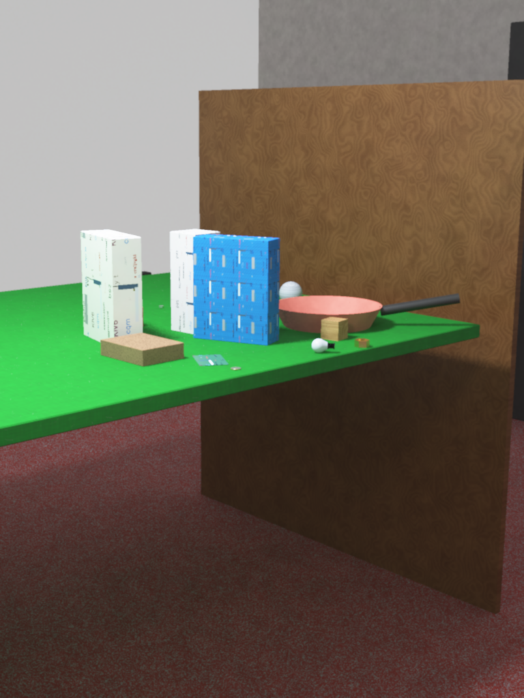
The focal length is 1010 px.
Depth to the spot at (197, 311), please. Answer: 206 cm.
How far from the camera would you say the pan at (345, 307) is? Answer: 231 cm.
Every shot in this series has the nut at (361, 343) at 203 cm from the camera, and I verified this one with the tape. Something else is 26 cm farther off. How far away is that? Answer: 229 cm.
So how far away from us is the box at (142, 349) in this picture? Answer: 186 cm.
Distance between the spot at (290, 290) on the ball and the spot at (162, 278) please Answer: 59 cm.
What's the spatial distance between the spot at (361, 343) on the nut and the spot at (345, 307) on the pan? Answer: 34 cm.
